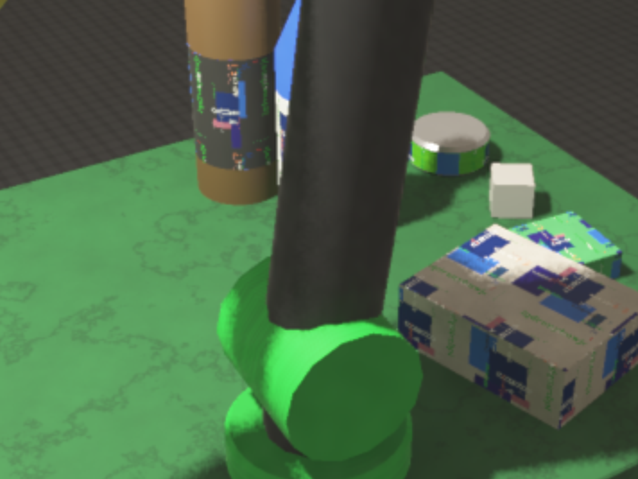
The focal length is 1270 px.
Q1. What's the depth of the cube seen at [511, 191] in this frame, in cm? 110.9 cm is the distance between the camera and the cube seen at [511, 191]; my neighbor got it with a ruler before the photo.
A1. 110.9

